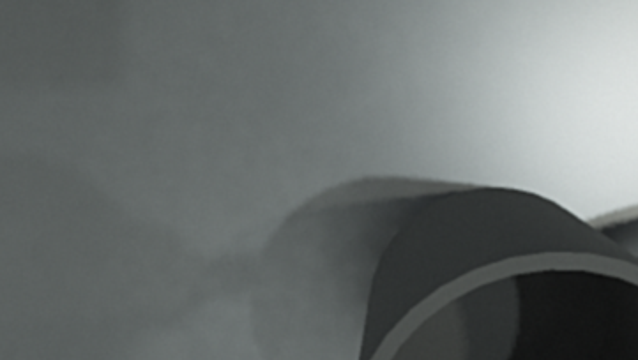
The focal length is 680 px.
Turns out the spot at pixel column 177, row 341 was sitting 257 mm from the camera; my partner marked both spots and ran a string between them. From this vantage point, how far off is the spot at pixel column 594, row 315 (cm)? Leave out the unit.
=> 23.2
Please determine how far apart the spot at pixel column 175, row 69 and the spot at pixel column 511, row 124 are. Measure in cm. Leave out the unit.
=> 11.5
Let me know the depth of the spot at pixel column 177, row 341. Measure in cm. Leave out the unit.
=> 25.7
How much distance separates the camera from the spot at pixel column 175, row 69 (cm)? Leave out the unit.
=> 24.5
